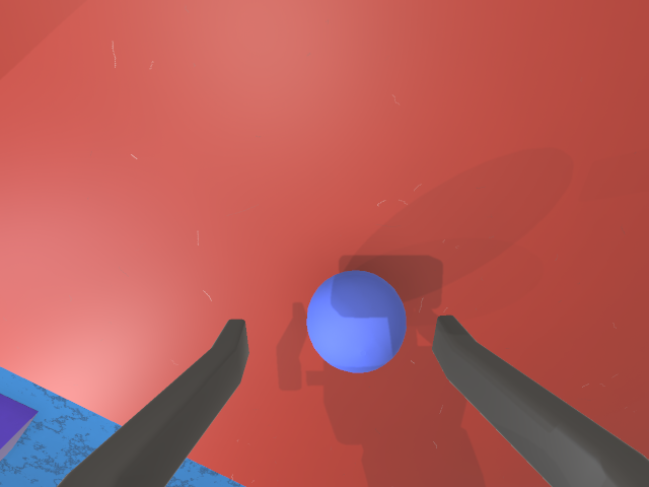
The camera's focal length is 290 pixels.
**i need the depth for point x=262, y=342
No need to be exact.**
Looks like 10 inches.

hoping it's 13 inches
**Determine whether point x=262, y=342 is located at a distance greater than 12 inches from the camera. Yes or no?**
No

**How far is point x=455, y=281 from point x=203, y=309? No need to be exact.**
About 8 inches, straight-line.

